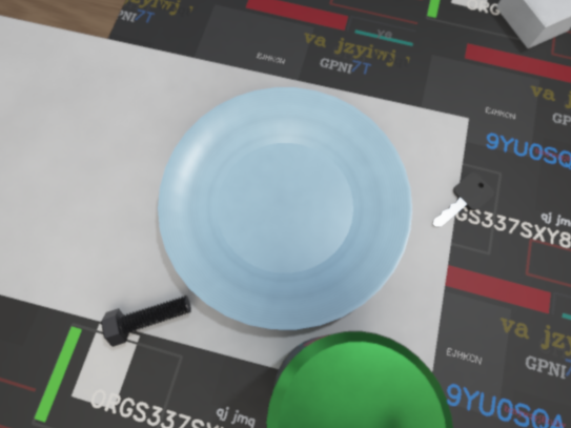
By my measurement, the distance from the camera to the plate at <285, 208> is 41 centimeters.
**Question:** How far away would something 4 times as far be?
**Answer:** 164 centimeters.

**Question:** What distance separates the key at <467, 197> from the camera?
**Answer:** Around 41.4 centimeters.

